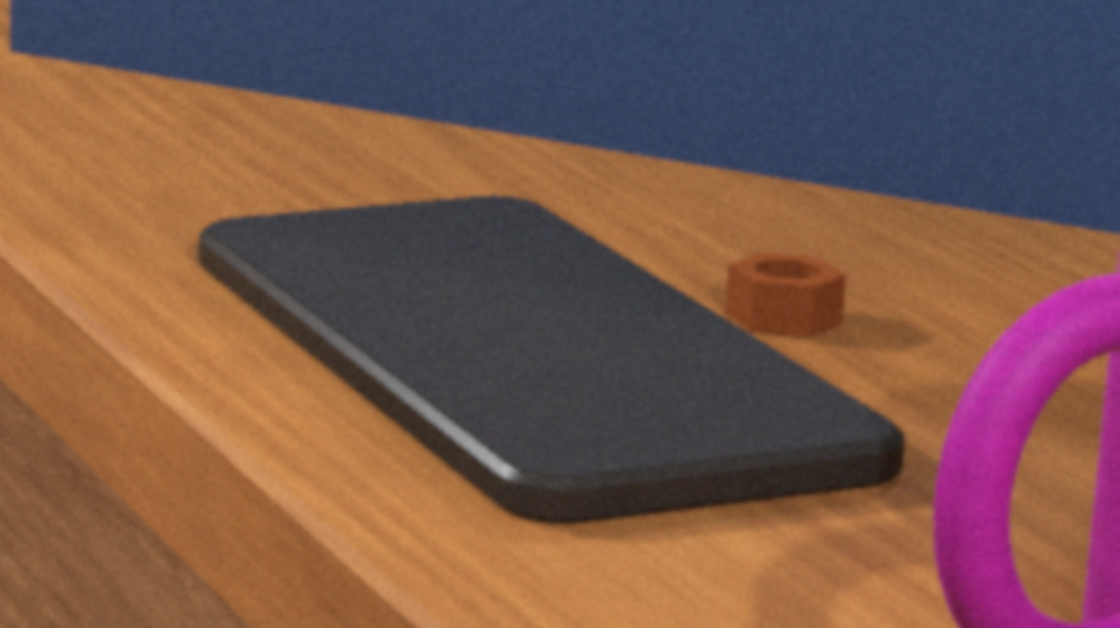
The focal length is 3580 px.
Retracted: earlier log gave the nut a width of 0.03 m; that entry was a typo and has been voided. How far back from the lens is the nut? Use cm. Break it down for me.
Real size ≈ 2.1 cm
Endpoints: (729, 290), (843, 299)
Size in pixels = sqrt((843 - 729)^2 + (299 - 290)^2) = 114 px
Depth = focal length * real size / size in pixels = 3580 * 2.1 / 114 = 65.9 cm
